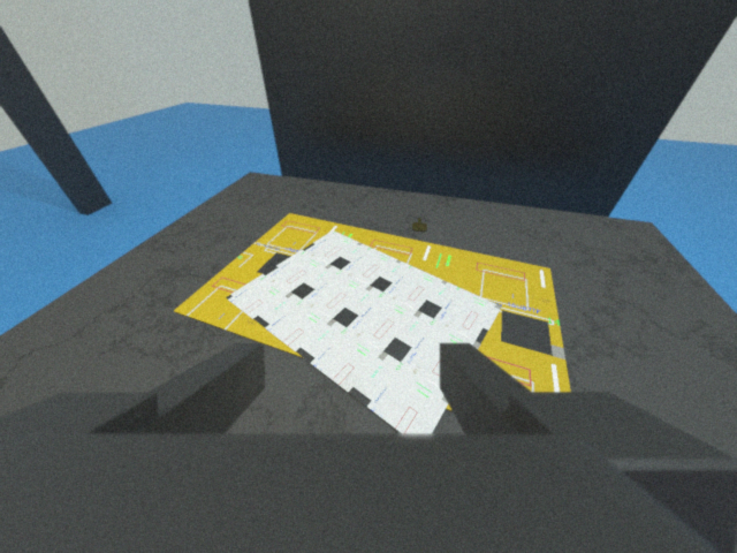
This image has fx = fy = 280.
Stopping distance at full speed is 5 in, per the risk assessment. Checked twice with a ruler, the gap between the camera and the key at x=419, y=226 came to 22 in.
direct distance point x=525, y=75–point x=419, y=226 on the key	17 in
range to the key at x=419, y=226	22 in
